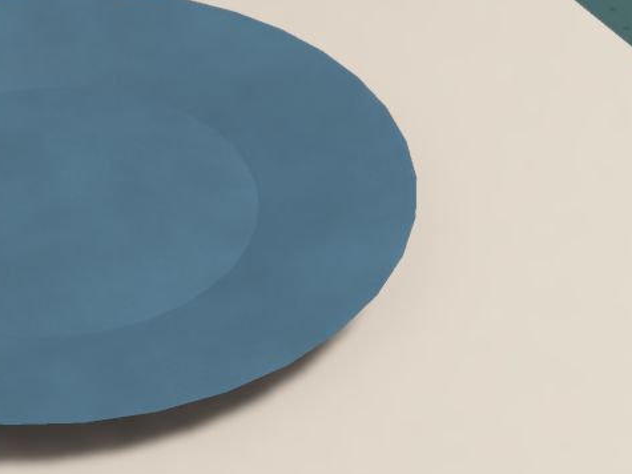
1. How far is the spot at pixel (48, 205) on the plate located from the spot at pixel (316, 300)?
11 centimeters
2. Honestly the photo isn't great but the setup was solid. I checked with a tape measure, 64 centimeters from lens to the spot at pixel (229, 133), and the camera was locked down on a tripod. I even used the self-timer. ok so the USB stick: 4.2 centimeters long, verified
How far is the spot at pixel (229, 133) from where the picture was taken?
64 centimeters
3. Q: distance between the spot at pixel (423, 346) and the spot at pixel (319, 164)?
9 centimeters
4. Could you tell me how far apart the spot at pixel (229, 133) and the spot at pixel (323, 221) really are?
7 centimeters
